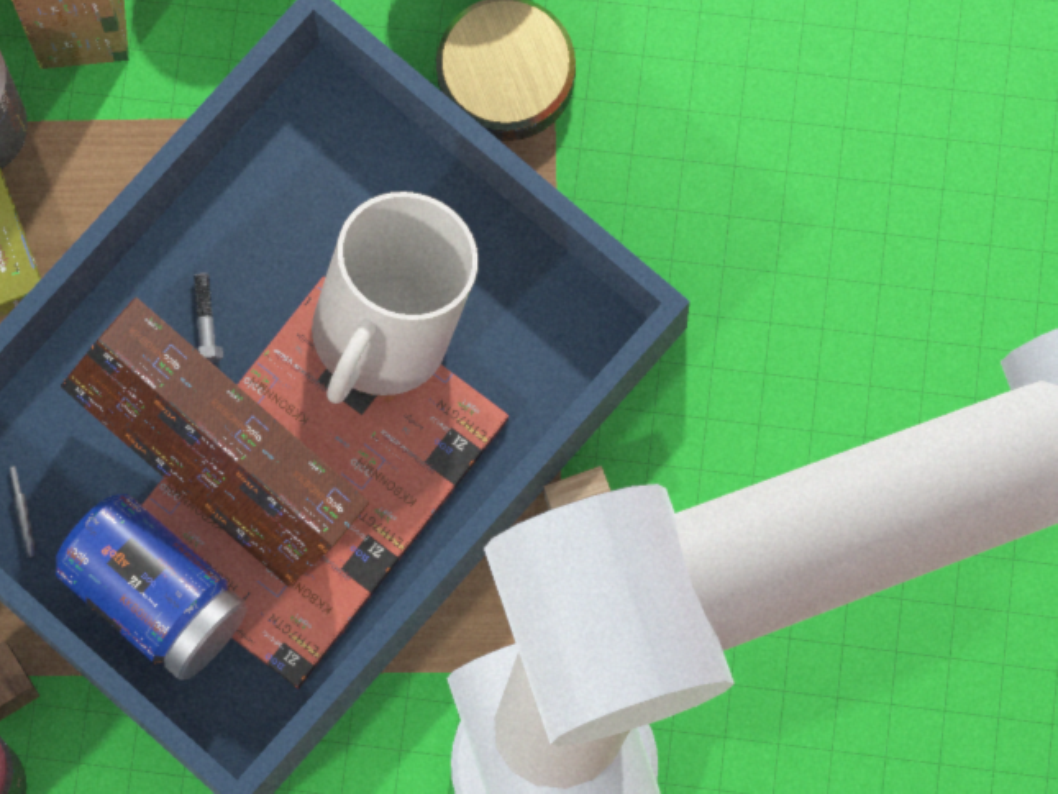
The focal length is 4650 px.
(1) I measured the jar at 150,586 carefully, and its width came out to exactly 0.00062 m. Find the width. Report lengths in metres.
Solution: 0.00062 m can't be right. It looks like about 0.06 m.
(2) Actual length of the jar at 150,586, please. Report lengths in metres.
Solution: 0.11 m
